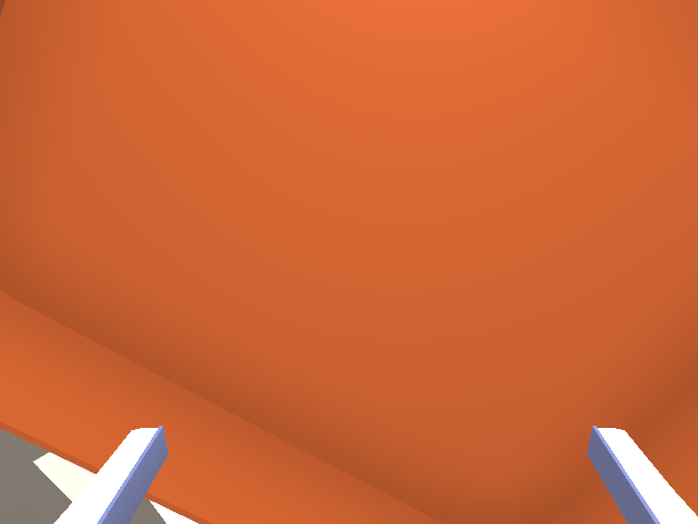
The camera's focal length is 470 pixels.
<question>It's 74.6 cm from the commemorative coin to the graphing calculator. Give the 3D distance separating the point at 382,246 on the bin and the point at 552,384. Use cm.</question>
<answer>approx. 9.5 cm</answer>
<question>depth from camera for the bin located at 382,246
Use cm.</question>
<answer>approx. 18.2 cm</answer>
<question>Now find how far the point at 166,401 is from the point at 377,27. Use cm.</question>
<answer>approx. 16.6 cm</answer>
